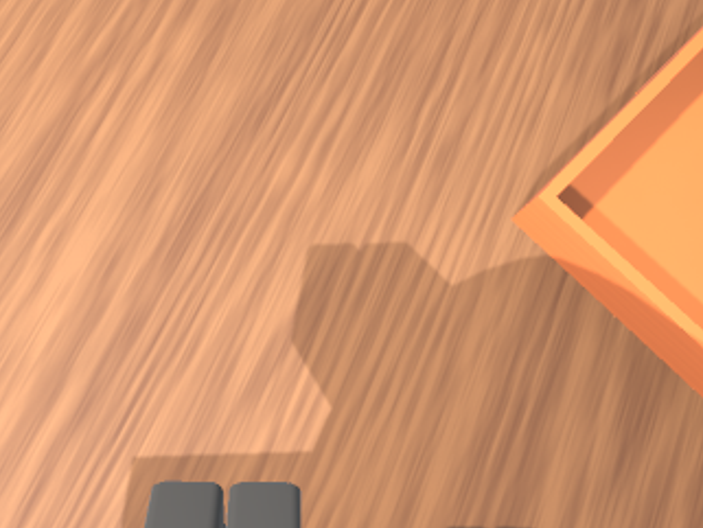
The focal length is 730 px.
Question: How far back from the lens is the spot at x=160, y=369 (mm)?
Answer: 223 mm

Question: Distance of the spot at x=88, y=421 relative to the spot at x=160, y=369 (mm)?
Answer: 26 mm

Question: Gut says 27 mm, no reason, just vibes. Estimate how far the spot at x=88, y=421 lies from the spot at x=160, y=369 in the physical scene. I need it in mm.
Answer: 26 mm

